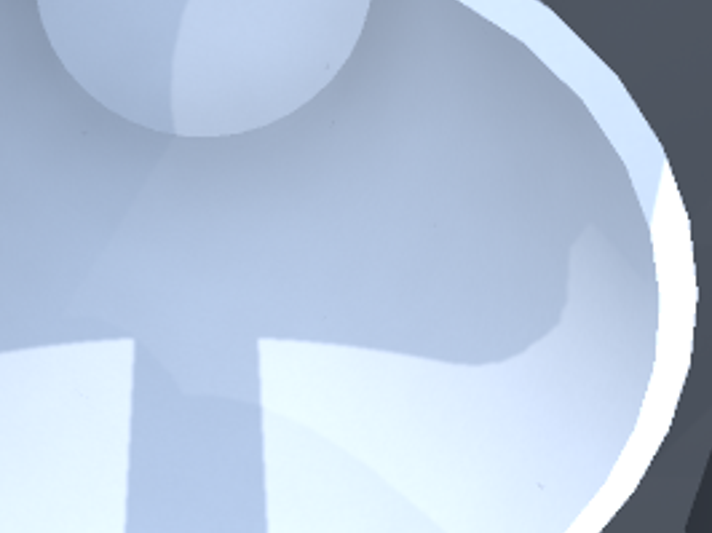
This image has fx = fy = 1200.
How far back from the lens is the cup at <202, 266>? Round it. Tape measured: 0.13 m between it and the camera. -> 0.13 m
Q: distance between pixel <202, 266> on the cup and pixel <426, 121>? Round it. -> 0.03 m
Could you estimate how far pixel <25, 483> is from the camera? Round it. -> 0.1 m
